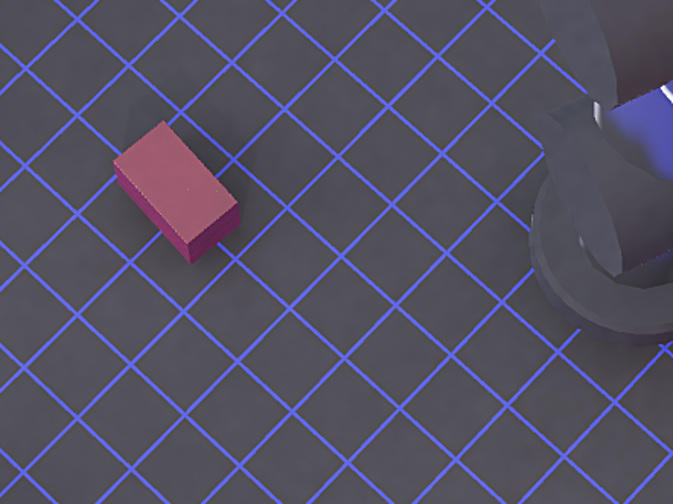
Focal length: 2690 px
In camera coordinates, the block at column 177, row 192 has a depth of 1.6 meters.
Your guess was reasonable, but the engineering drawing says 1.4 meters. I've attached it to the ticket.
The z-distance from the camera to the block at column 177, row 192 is 1.4 meters.
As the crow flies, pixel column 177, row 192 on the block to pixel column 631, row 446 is 0.27 meters.
